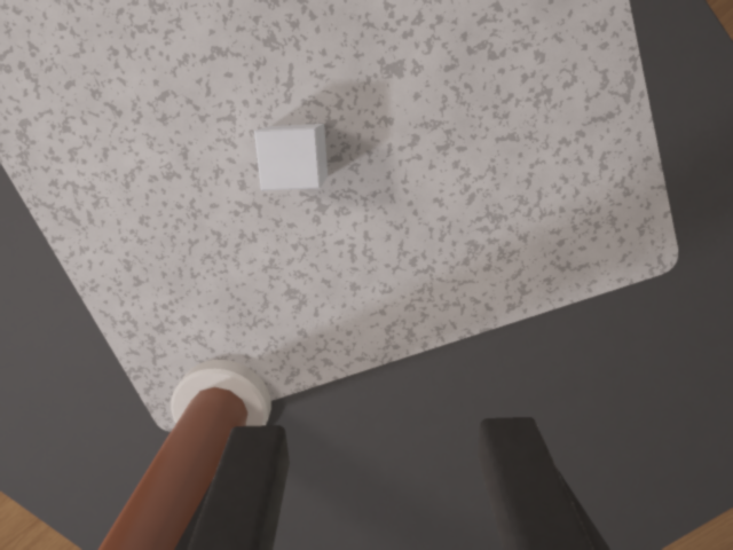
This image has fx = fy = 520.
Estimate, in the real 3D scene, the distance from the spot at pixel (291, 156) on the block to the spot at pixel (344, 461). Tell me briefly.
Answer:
They're about 31.2 cm apart.
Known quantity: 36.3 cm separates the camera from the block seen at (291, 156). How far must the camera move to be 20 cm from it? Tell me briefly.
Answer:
That comes to 16.3 cm.
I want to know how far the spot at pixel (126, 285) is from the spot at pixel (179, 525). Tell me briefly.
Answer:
I get 22.3 cm.
